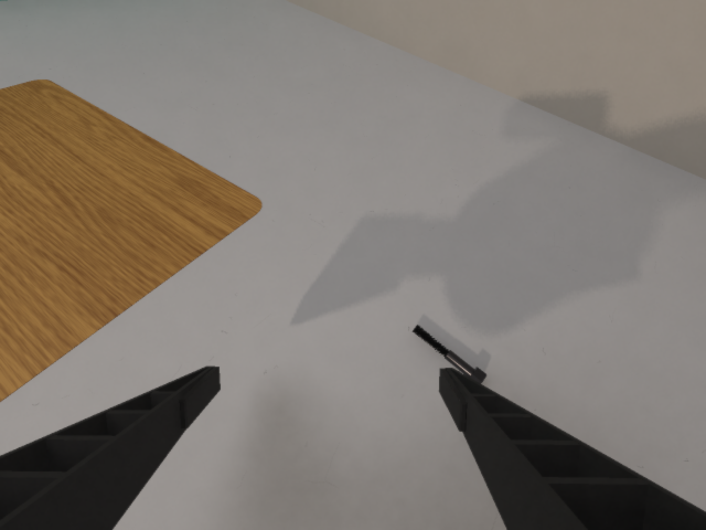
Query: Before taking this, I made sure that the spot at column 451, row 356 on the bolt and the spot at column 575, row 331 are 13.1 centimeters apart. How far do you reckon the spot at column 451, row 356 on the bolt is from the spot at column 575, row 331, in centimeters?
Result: 13.1 centimetres
